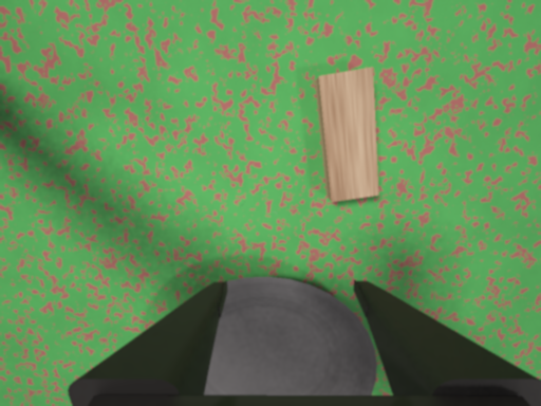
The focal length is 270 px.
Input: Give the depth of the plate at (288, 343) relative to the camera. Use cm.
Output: 27.9 cm
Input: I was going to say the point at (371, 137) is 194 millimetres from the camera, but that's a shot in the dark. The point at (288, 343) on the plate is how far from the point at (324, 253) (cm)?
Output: 10.6 cm
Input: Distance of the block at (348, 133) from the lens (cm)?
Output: 20.6 cm
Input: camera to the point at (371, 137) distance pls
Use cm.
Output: 20.7 cm
